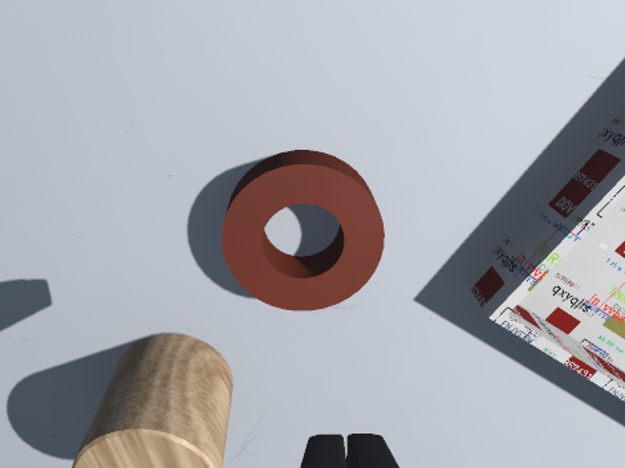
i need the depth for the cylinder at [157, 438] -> 18.8 centimetres.
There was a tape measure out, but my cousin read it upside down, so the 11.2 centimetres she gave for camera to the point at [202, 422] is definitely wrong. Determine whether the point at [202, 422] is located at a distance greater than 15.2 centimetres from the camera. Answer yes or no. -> Yes.
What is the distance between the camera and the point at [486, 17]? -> Depth: 19 centimetres.
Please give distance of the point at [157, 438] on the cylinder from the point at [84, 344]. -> roughly 7.6 centimetres
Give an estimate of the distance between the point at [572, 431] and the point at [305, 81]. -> It's about 22.3 centimetres.
